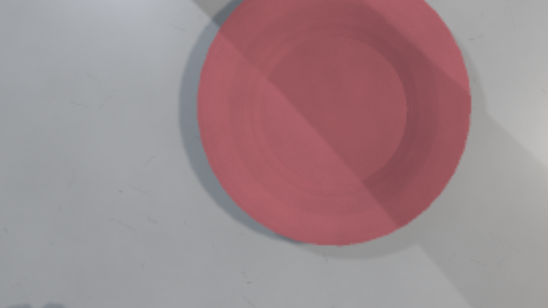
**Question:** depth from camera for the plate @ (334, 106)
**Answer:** 274 mm.

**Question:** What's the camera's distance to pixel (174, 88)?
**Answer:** Roughly 291 mm from the viewpoint.

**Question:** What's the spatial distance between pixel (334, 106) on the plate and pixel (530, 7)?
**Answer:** 116 mm or so.

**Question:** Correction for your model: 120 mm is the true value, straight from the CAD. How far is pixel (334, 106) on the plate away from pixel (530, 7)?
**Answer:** It's 120 mm, as stated.

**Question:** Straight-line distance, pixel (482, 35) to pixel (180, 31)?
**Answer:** Straight line: 167 mm.

